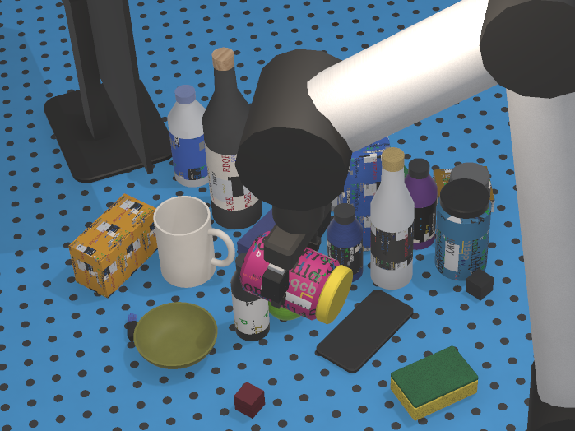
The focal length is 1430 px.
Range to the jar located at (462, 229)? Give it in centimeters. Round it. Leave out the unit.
197
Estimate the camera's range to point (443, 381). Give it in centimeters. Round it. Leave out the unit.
188
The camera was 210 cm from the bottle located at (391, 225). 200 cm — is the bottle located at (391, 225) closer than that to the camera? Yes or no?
no
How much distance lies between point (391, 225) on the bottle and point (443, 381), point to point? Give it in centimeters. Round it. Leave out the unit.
24
